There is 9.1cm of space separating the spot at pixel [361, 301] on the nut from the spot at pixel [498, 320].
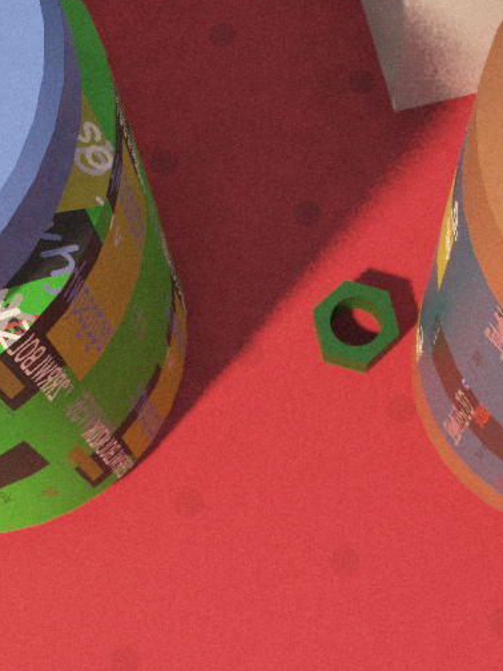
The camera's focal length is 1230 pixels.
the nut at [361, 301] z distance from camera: 25.6cm
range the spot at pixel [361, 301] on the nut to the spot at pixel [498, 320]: 9.1cm
